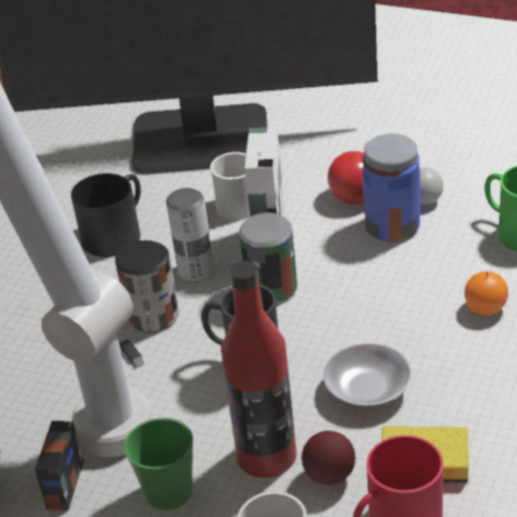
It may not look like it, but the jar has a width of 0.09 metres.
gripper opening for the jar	0.09 metres
